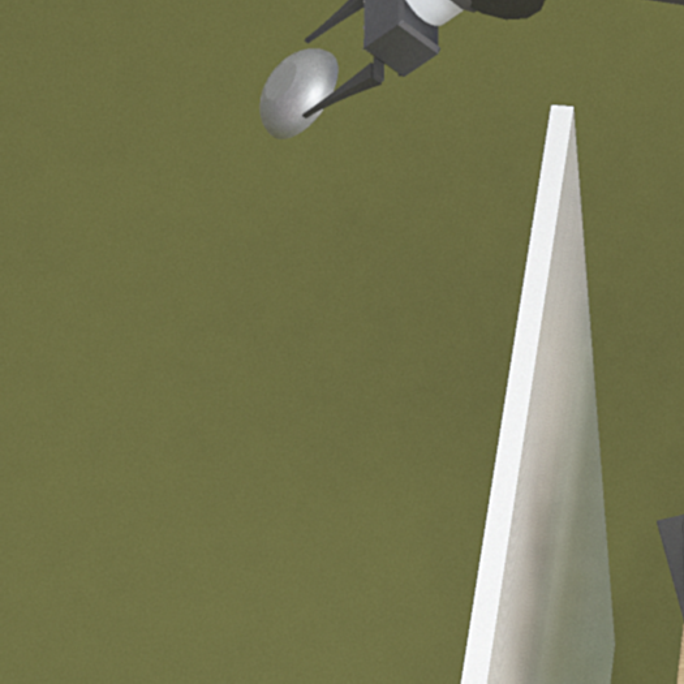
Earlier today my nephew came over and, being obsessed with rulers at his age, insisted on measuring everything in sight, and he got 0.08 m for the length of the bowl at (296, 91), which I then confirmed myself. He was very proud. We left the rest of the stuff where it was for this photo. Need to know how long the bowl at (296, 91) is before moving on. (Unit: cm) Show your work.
Physical span ≈ 8.0 cm (from the question)
Answer: 8.0 cm
